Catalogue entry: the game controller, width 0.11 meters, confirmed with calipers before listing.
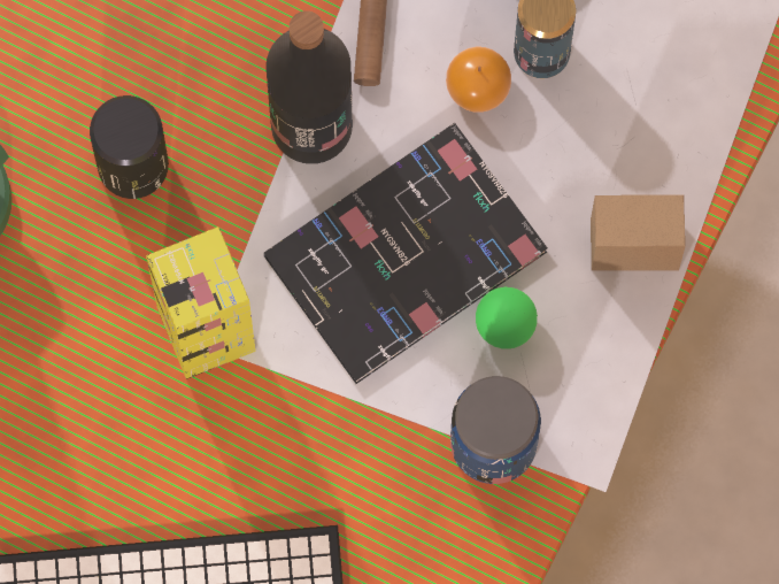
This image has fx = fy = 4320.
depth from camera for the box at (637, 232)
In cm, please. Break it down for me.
True span ≈ 8.4 cm
Edges: (590, 233), (683, 232)
Span in pixels = √((683 − 590)² + (233 − 232)²) = 93 px
Distance from the camera = focal length × true span / span in pixels = 4320 × 8.4 / 93 = 390.2 cm
